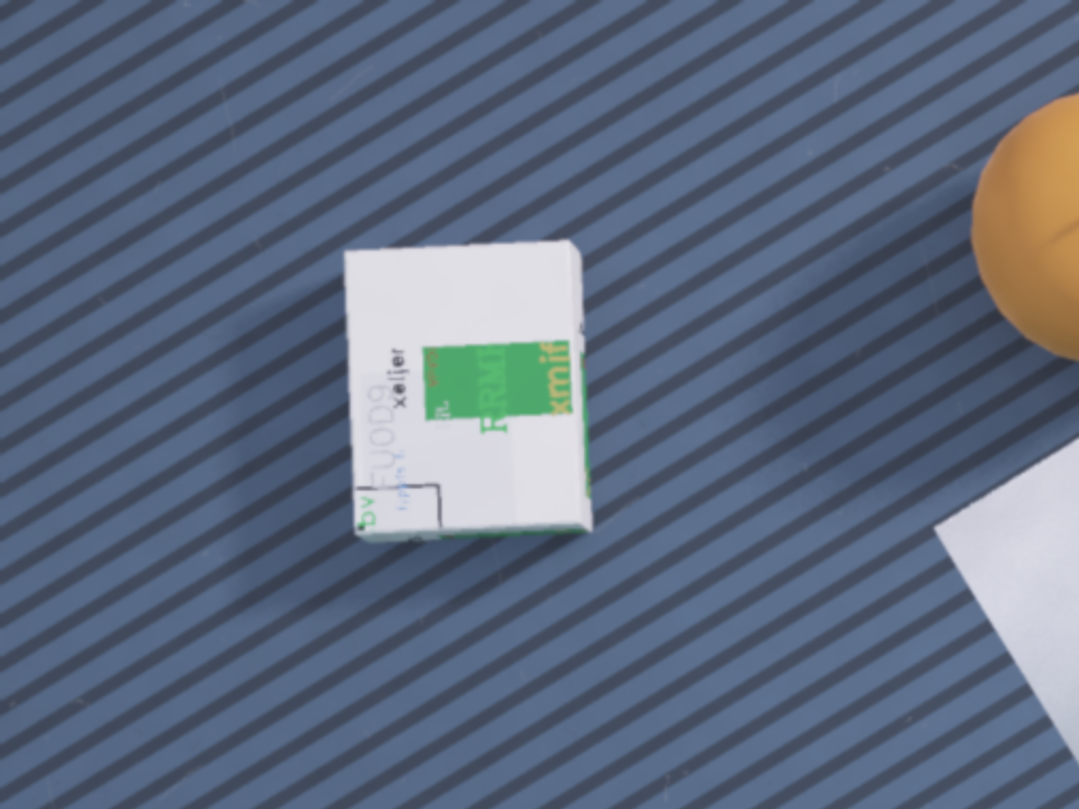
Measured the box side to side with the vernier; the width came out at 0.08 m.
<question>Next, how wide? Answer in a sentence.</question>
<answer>Width-wise, the box comes in at 0.08 m.</answer>
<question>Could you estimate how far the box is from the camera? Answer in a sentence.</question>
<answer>The box has a depth from the camera of 2.17 m.</answer>
